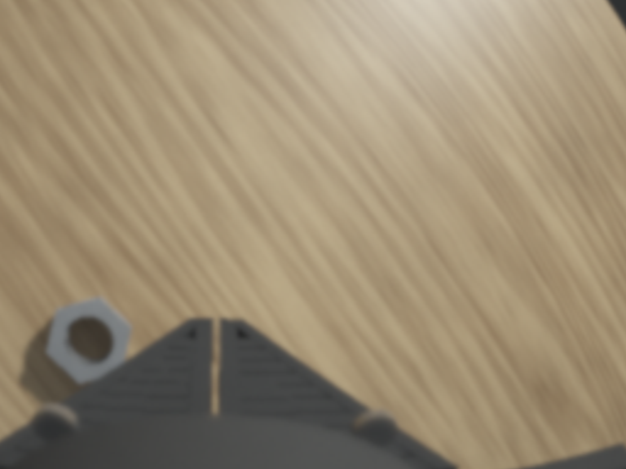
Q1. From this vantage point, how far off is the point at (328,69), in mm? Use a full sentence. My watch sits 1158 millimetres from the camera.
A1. The range from the camera to the point at (328,69) is 155 millimetres.

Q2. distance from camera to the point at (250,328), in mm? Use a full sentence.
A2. The distance from the camera to the point at (250,328) is 101 millimetres.

